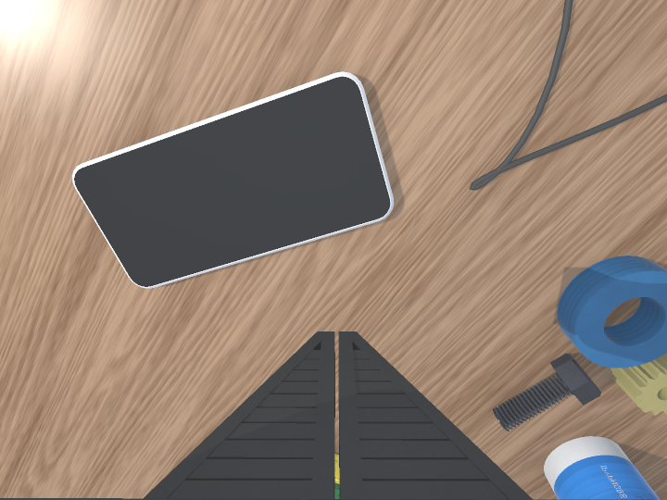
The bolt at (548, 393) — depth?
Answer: approximately 236 millimetres
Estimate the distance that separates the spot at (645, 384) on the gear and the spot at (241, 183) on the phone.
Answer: approximately 256 millimetres
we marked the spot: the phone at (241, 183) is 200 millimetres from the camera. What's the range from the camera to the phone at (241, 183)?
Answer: 200 millimetres
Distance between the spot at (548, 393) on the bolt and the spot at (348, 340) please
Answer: approximately 207 millimetres
